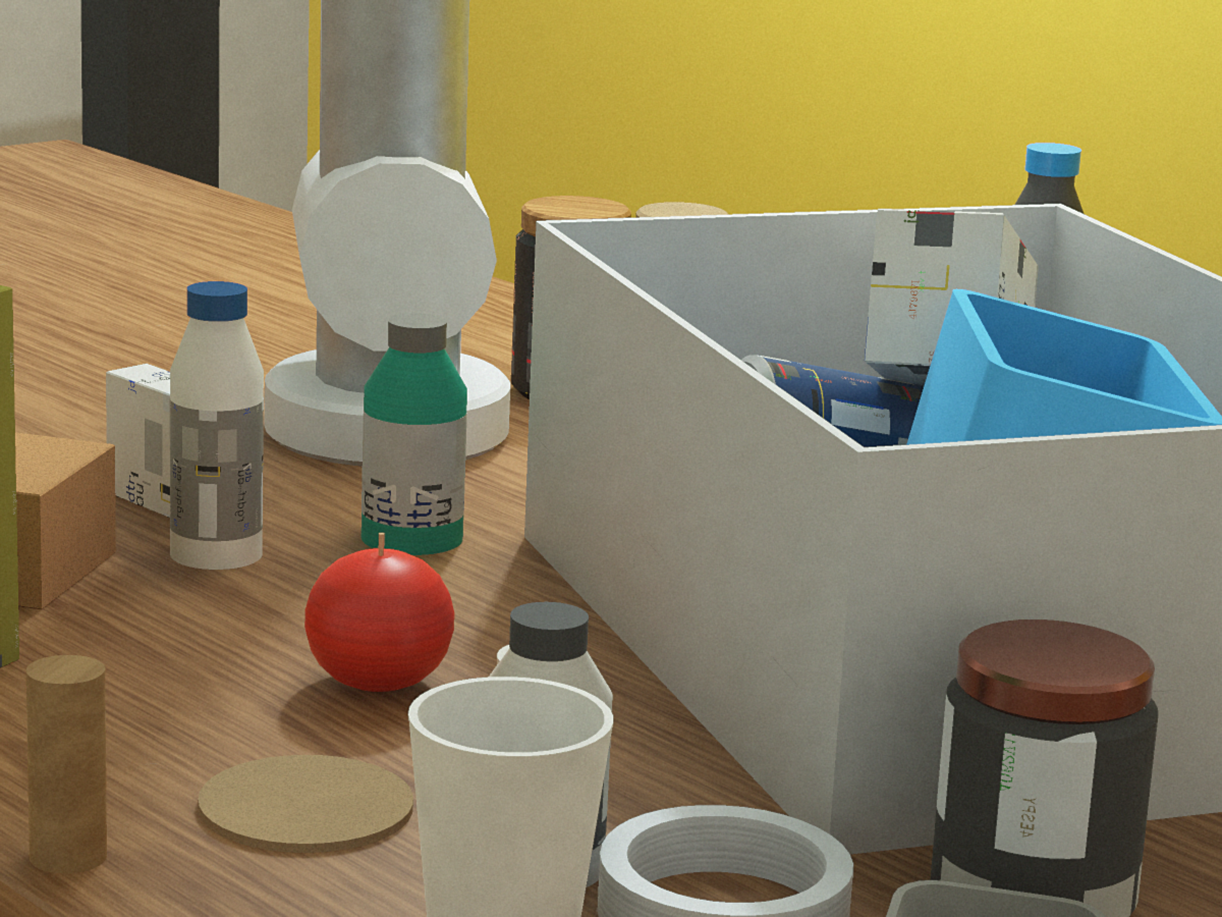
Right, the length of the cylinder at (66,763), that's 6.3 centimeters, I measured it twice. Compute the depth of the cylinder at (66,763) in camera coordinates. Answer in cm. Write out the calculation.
True span = 6.3 cm (as stated)
Opposite edges: (65, 655), (69, 872)
Apparent span = √((69 - 65)² + (872 - 655)²) = 217 px
Focal length ≈ 2830 px
Distance = focal length × true span / apparent span = 2830 × 6.3 / 217 = 82.2 cm
